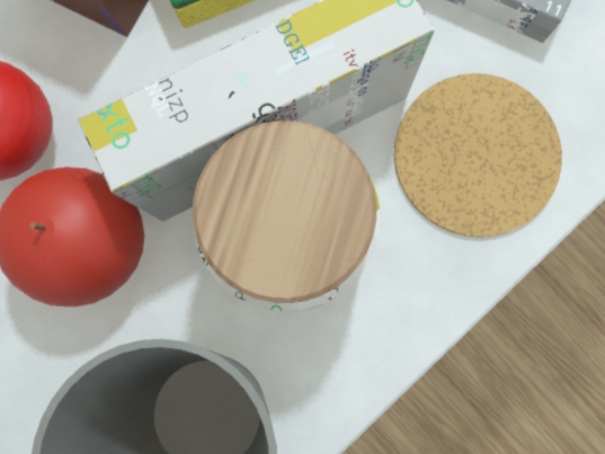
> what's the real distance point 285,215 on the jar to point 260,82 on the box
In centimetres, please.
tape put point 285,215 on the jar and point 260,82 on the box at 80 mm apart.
8 cm
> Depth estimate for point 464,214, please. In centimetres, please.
44.1 cm
